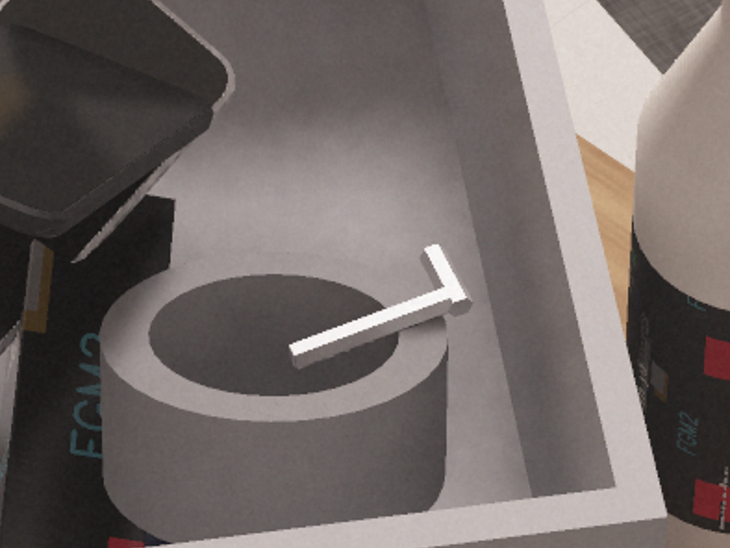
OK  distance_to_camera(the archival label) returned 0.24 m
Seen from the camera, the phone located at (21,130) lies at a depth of 1.3 m.
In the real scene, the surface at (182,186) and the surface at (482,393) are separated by 0.14 m, point to point.
